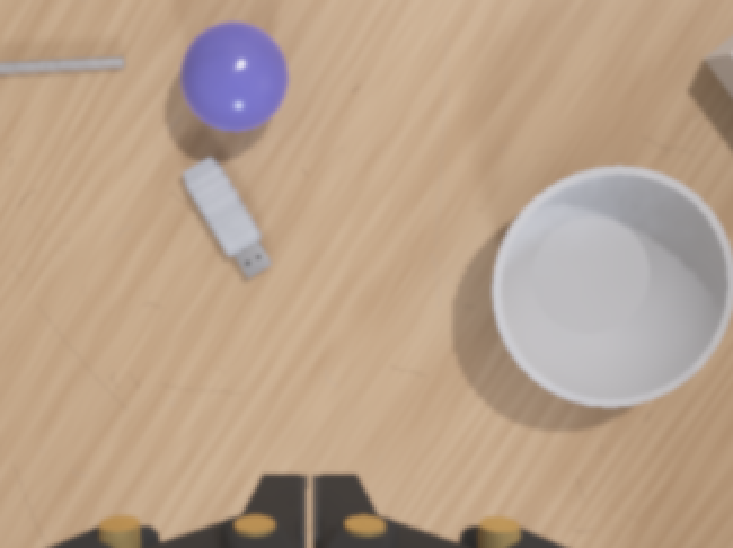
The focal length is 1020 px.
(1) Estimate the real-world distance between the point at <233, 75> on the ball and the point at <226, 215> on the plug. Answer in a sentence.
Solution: In the real scene, the point at <233, 75> on the ball and the point at <226, 215> on the plug are separated by 6.6 cm, point to point.
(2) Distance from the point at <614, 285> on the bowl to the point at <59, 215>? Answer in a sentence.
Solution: Measured point to point, the point at <614, 285> on the bowl and the point at <59, 215> are 23.7 cm apart.
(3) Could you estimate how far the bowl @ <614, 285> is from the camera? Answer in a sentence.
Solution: The distance from the camera to the bowl @ <614, 285> is 43.8 cm.
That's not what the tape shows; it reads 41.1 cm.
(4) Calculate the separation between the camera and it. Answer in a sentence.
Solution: The distance between the lens and the bowl @ <614, 285> is 41.1 cm.
